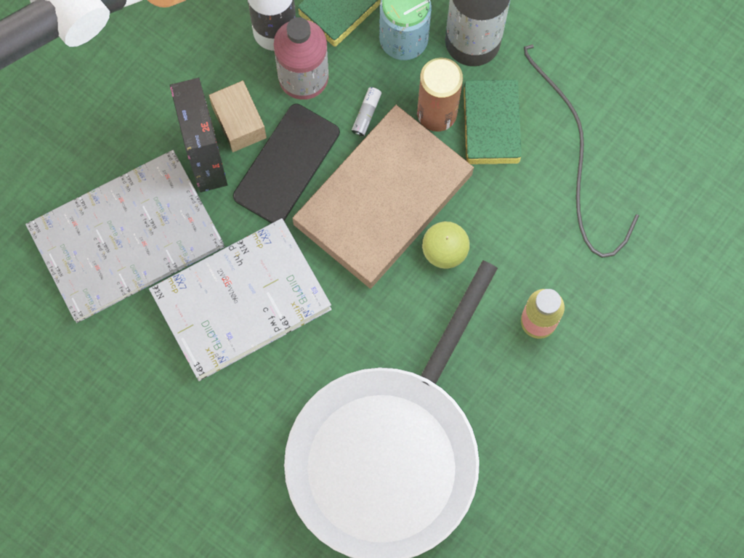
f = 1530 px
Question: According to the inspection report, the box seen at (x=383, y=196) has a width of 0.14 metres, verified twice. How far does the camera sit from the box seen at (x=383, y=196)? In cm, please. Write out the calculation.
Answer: True span = 14.0 cm (from the question)
Edges: (344, 161), (422, 230)
Span in pixels = sqrt((422 - 344)^2 + (230 - 161)^2) = 104 px
Depth = focal length * true span / span in pixels = 1530 * 14.0 / 104 = 206.0 cm
